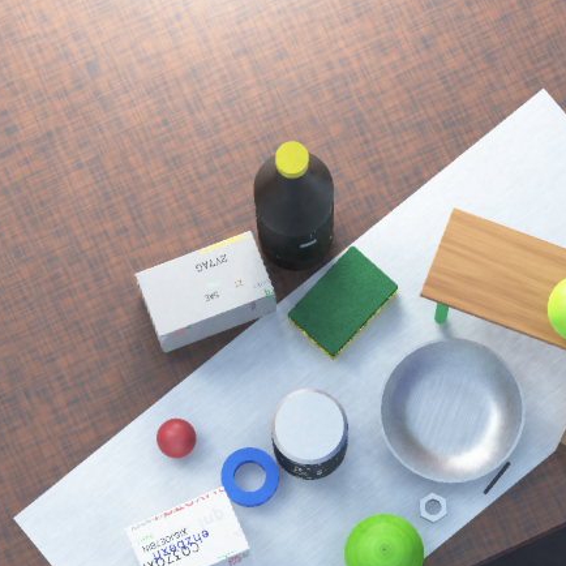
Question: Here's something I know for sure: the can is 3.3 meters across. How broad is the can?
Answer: I think there's been a mix-up: it looks like 0.07 meters, not 3.3 meters.

